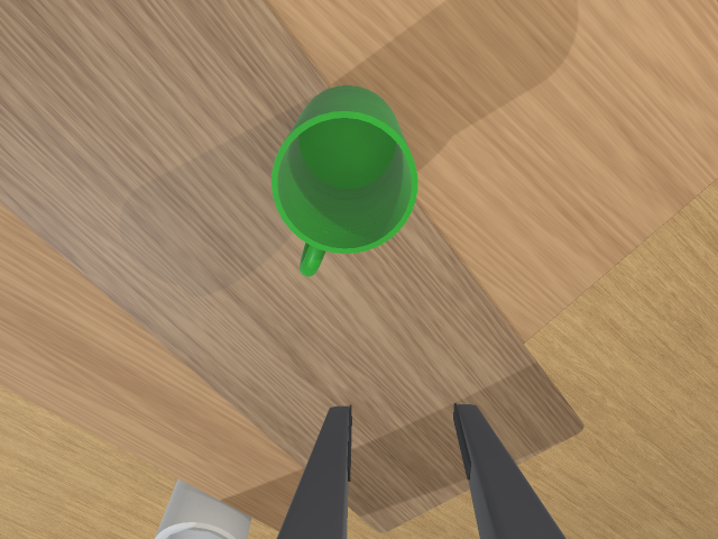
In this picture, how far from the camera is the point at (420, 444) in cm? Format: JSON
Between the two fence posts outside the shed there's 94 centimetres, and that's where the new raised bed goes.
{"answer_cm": 46.2}

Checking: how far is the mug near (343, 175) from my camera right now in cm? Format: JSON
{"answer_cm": 34.7}

